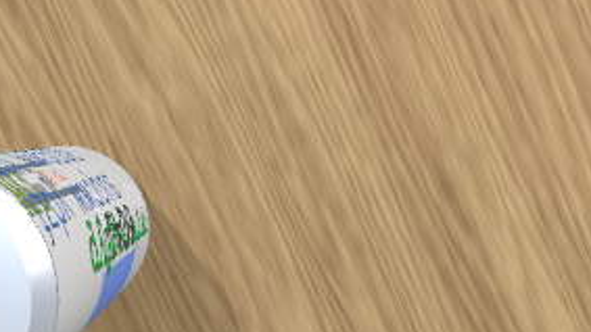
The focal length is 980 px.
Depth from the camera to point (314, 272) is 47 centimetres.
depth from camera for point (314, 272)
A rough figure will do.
47 centimetres.
